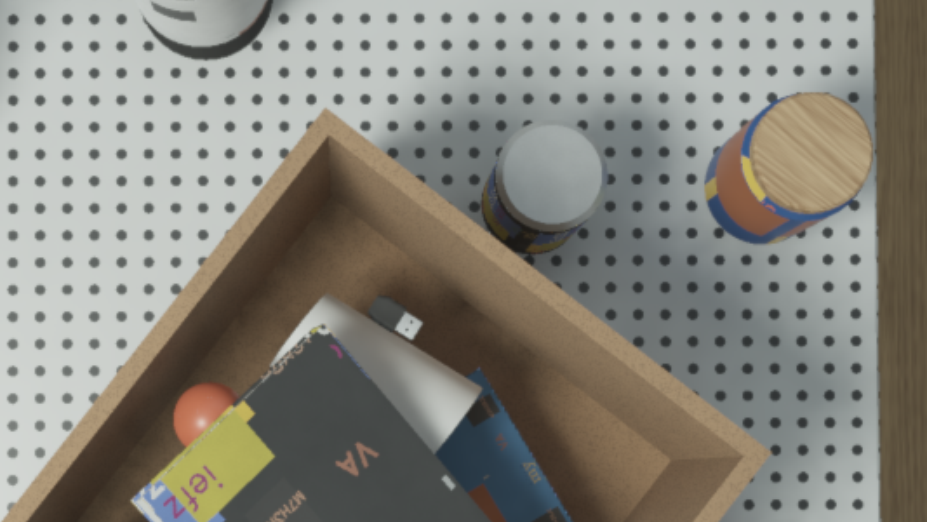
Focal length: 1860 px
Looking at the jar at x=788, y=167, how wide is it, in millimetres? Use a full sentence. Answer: The span of the jar at x=788, y=167 from edge to edge is 71 millimeters.
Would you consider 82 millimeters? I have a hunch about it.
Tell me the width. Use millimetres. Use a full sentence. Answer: The true width of the jar at x=788, y=167 is 71 millimeters.
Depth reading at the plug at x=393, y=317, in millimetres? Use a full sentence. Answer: The depth of the plug at x=393, y=317 is 1090 millimeters.
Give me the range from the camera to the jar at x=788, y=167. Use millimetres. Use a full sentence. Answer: The depth of the jar at x=788, y=167 is 1073 millimeters.
